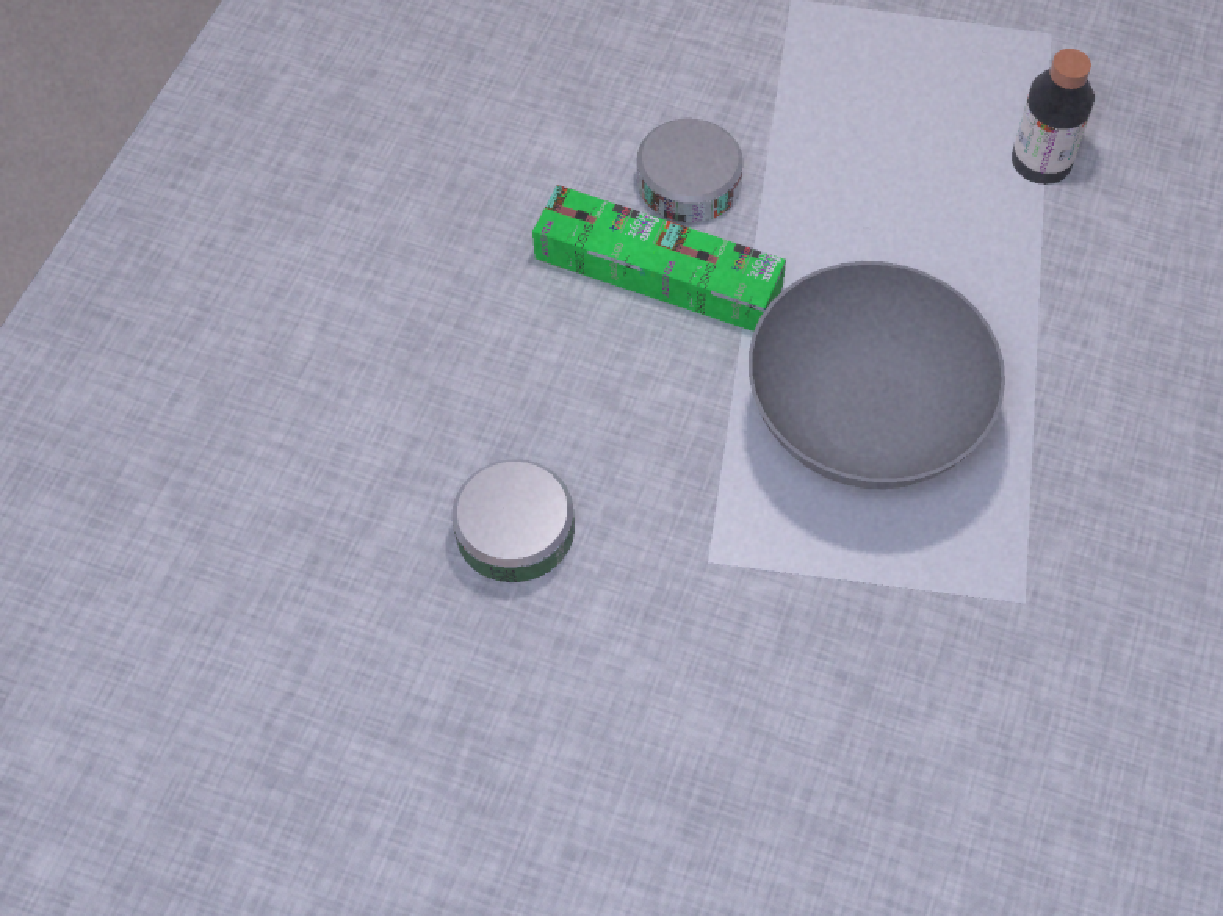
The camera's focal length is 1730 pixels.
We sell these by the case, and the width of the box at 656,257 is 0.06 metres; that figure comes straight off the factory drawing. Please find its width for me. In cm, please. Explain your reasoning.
Physical size = 6.0 cm (from the question)
No estimate is needed, so the answer is 6.0 cm.
